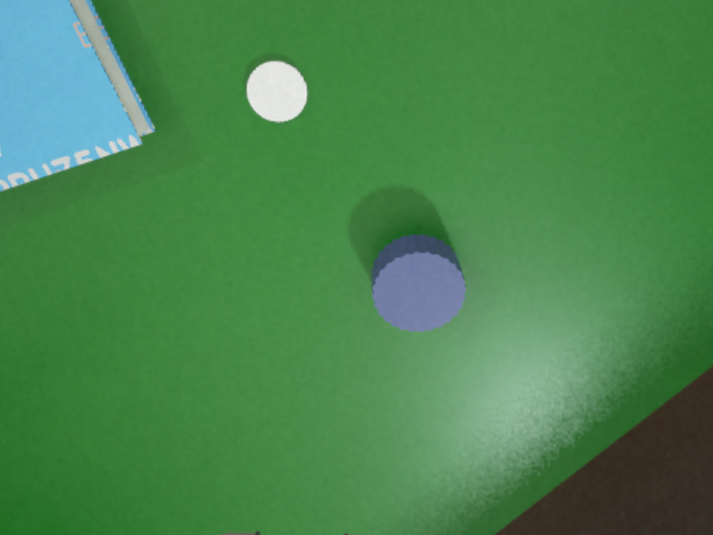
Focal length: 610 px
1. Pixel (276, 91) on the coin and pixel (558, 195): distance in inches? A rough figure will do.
5
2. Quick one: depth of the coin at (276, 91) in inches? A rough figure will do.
9
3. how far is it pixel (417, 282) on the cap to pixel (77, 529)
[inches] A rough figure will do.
10
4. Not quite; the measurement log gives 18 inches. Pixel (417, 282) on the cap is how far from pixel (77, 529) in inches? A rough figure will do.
18
